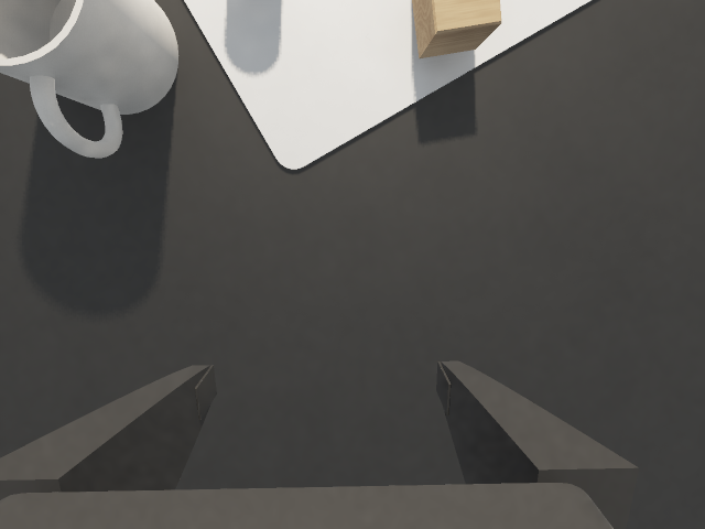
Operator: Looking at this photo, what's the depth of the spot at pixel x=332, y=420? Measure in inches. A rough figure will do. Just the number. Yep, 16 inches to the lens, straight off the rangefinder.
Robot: 16
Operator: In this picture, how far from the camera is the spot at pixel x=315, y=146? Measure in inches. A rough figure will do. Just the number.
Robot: 14
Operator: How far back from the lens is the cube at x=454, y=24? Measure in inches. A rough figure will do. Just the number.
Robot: 11
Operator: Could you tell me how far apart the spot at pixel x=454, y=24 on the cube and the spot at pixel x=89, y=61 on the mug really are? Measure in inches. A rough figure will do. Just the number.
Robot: 10
